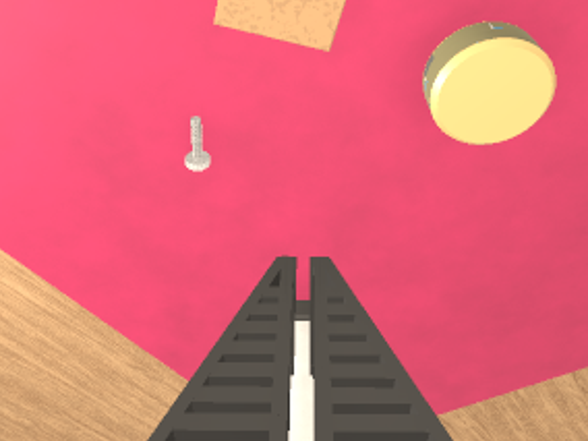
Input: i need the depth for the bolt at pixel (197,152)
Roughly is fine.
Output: 16 inches.
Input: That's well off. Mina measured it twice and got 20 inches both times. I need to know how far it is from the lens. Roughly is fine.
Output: 20 inches.
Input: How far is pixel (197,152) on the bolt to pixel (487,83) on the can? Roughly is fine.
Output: 11 inches.
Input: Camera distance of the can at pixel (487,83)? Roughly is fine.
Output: 17 inches.
